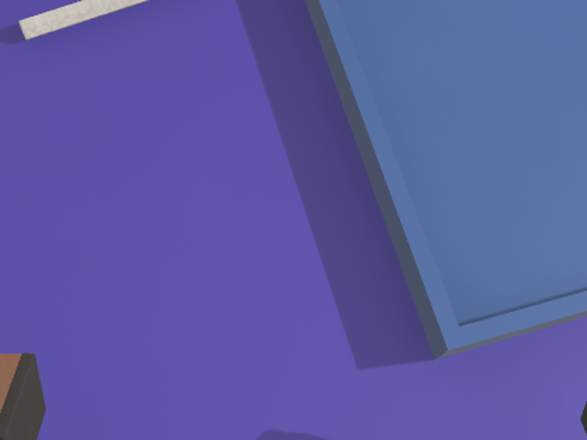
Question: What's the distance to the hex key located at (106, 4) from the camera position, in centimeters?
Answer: 20.2 centimeters

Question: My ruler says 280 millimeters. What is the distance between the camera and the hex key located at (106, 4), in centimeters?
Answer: 28 centimeters

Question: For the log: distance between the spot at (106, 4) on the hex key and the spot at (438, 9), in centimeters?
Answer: 11.9 centimeters

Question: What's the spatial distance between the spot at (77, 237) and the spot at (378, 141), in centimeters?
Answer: 10.2 centimeters

